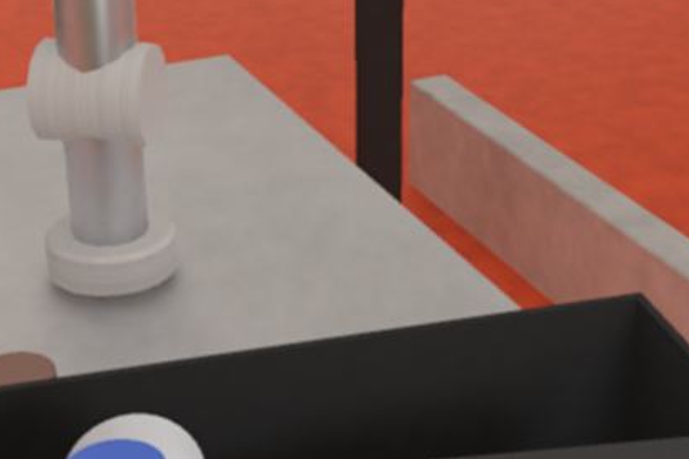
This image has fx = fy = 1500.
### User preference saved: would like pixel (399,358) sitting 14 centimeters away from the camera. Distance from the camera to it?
Roughly 87.2 centimeters

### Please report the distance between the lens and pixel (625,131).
Roughly 305.5 centimeters

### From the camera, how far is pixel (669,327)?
Roughly 86.7 centimeters

